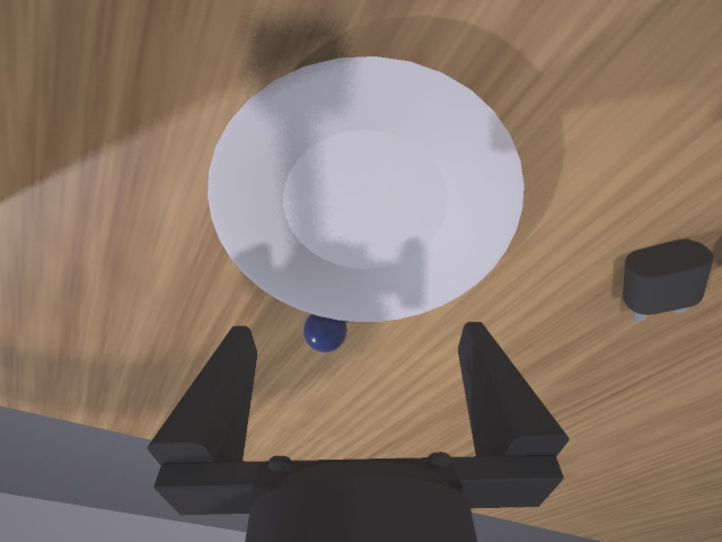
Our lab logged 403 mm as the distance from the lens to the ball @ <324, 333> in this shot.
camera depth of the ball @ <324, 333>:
403 mm
